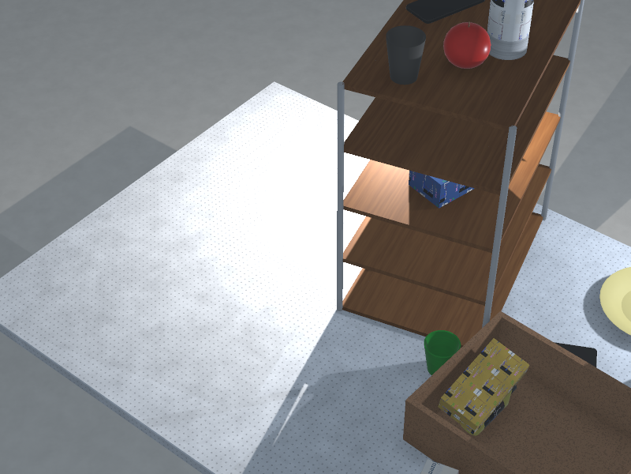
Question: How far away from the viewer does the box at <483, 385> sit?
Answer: 209cm

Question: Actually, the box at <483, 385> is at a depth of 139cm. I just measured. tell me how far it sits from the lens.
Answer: 139cm

